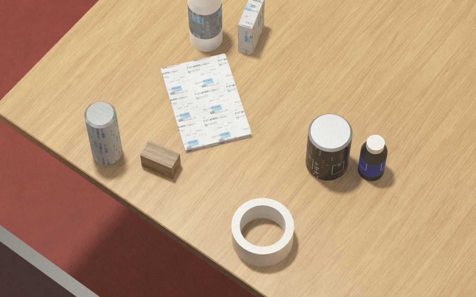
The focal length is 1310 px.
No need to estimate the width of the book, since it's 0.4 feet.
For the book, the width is 0.4 feet.
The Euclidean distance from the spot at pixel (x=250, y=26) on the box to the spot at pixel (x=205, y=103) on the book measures 0.5 feet.
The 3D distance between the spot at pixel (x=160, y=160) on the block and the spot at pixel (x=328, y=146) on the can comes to 1 foot.
